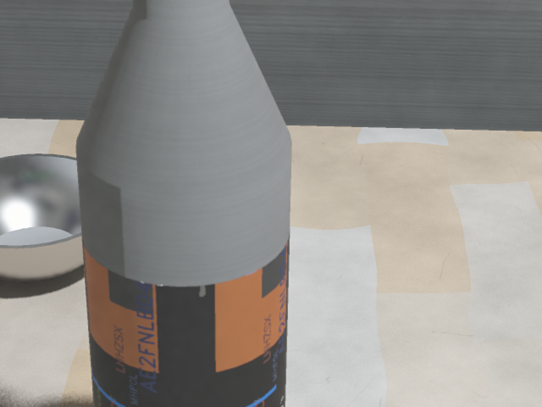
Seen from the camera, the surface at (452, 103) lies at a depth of 105 centimetres.
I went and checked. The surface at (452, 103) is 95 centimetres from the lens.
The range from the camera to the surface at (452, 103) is 95 centimetres.
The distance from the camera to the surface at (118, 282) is 41 centimetres.
